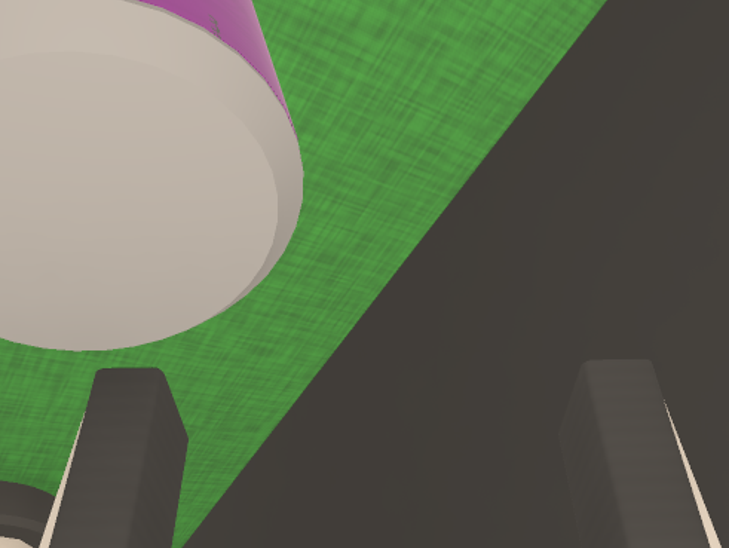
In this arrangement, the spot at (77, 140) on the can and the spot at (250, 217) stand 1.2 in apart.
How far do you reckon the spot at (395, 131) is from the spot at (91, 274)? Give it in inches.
9.4
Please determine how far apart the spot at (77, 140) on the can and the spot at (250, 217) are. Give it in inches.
1.2
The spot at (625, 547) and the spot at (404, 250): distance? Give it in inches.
11.2
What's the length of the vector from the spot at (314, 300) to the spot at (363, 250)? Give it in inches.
1.7
